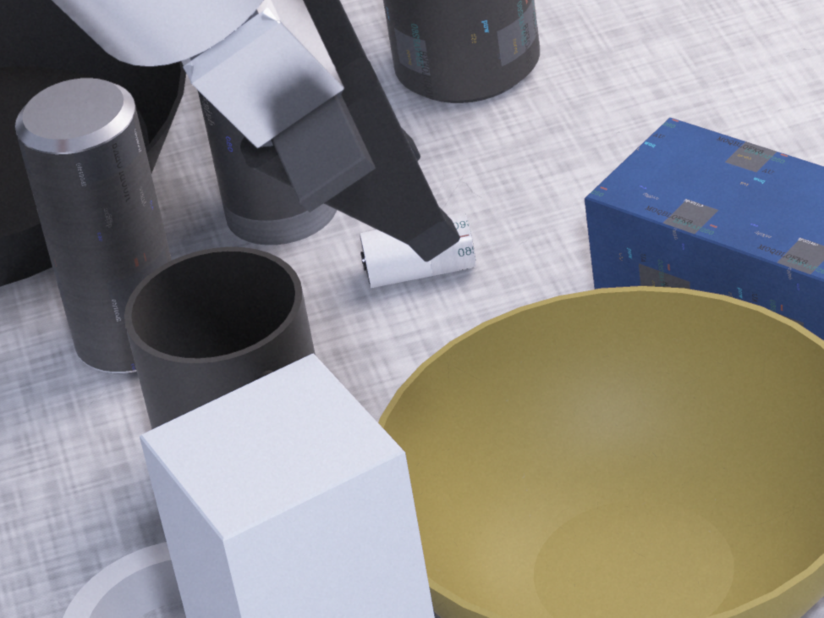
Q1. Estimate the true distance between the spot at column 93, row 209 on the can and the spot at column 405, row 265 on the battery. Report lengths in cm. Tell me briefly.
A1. Looks like 15.6cm.

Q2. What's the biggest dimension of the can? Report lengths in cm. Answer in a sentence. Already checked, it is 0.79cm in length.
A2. Roughly 13.9cm. The 0.79cm figure must have the wrong number or unit.

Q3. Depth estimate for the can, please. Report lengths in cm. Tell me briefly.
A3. About 117.1cm.

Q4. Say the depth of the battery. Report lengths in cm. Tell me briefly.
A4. About 123.6cm.

